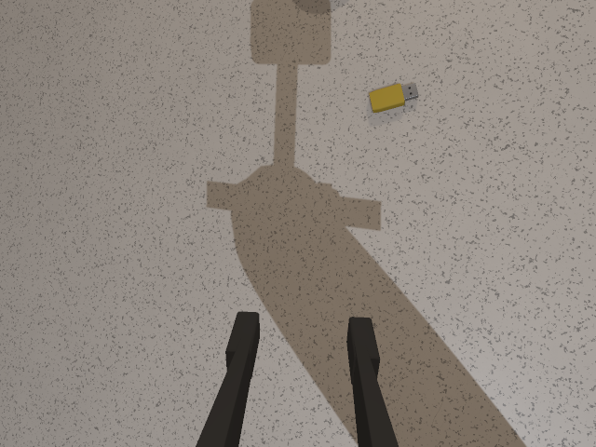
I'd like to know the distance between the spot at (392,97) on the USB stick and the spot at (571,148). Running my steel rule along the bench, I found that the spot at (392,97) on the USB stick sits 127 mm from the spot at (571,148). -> That's given as 127 mm.
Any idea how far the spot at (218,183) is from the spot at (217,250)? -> I get 58 mm.
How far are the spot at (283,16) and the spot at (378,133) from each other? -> 140 mm
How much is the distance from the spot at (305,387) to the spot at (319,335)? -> Straight line: 40 mm.
